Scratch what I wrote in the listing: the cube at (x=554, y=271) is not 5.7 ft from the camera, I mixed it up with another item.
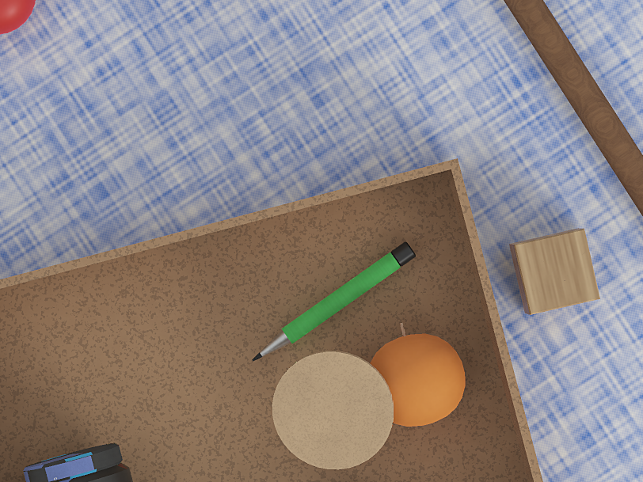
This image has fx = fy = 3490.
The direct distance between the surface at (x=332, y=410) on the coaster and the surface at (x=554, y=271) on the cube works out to 0.6 ft.
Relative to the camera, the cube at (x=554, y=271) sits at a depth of 8.5 ft.
